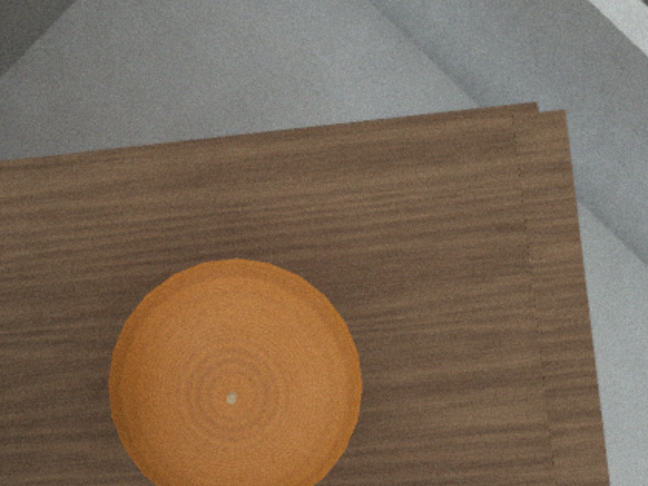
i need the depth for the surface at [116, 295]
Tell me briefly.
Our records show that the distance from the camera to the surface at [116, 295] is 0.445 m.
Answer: According to the information above, 0.445 m.
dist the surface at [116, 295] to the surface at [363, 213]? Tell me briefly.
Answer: 0.084 m
